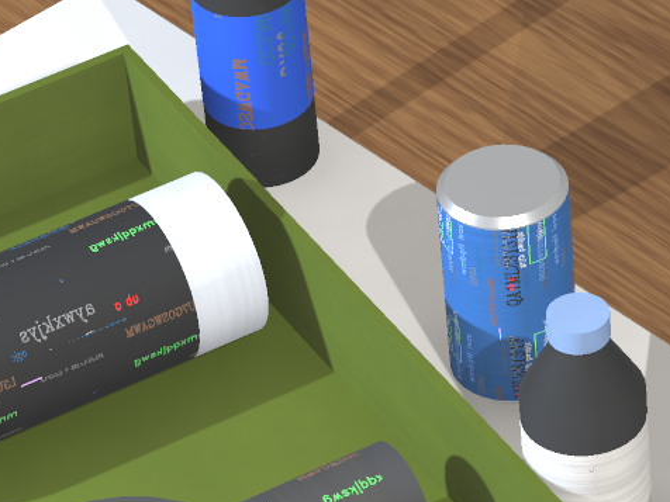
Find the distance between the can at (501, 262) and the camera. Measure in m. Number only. 2.32
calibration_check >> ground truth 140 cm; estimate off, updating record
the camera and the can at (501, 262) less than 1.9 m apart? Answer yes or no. Yes.
